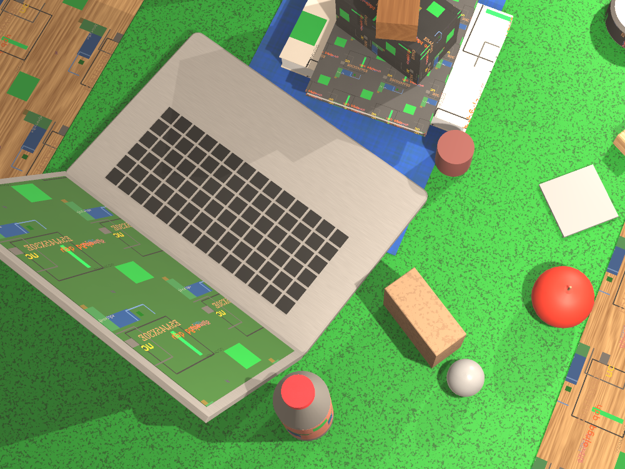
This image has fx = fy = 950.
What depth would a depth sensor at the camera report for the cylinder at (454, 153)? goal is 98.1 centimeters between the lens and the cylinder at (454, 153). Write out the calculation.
True size ≈ 4.0 cm
Opposite edges: (436, 148), (472, 157)
Size in the image = √((472 − 436)² + (157 − 148)²) = 37 px
Distance from the camera = focal length × true size ÷ size in the image = 950 × 4.0 ÷ 37 = 102.7 cm
